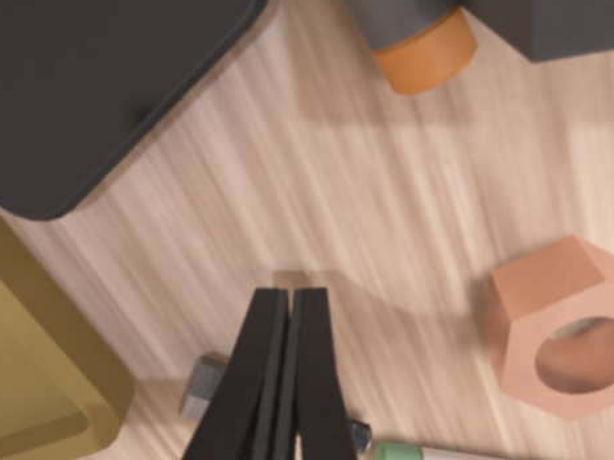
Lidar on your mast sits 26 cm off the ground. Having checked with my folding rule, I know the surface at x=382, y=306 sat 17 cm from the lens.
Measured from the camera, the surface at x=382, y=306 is 17 cm away.
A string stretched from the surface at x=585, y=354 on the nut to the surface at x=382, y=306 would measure 6 cm.
